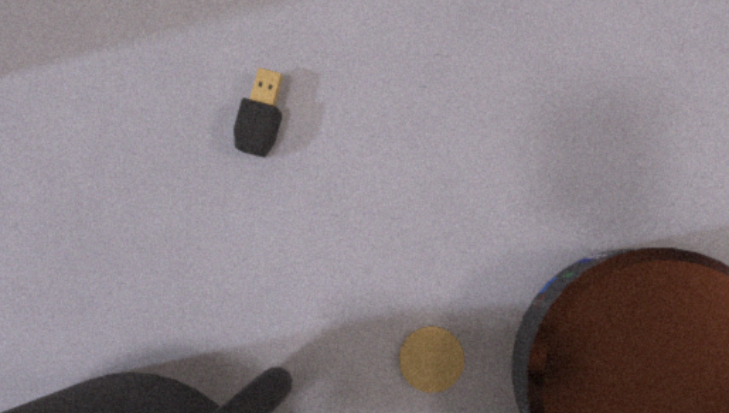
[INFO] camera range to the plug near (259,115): 0.214 m
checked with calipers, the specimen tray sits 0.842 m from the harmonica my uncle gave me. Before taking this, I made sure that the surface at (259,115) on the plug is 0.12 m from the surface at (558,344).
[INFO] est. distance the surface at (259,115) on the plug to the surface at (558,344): 0.12 m
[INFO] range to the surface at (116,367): 0.216 m
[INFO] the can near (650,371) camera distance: 0.171 m
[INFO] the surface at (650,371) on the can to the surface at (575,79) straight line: 0.103 m
